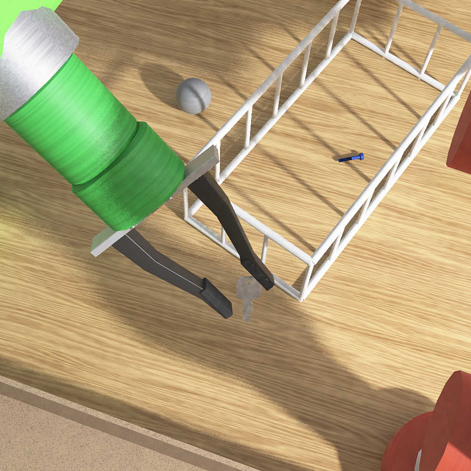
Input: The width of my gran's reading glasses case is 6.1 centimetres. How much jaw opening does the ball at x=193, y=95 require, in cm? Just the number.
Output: 3.9
